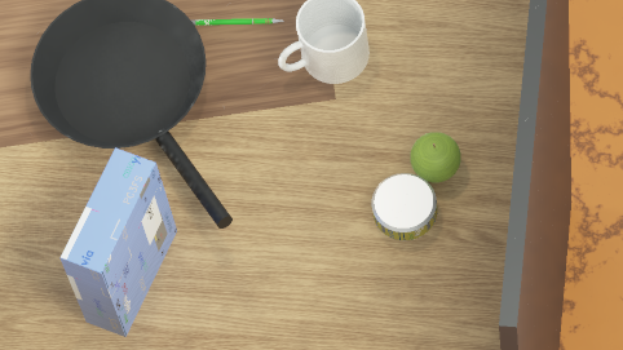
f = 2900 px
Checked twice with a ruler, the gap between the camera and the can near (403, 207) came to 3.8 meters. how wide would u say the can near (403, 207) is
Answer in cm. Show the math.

Distance: about 380.0 cm (from the question)
Endpoints: (371, 206), (436, 206)
Apparent size = 436 - 371 = 65 px
True size = distance * apparent size / focal length = 380.0 * 65 / 2900 = 8.5 cm
